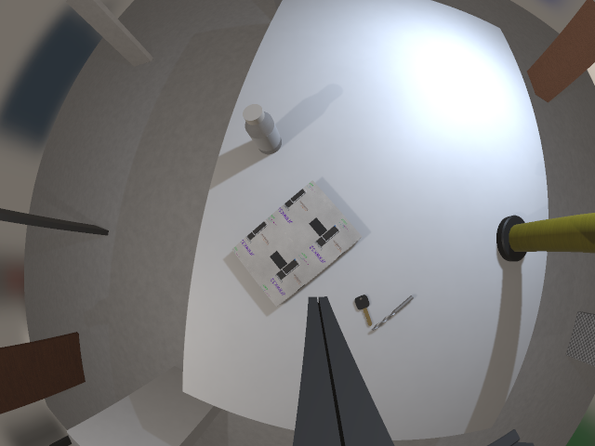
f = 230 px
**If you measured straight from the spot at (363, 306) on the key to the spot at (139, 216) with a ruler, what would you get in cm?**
175.9 cm

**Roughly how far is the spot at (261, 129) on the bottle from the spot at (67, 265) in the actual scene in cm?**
281.6 cm

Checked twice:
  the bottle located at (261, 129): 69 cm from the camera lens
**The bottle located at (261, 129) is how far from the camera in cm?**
69 cm

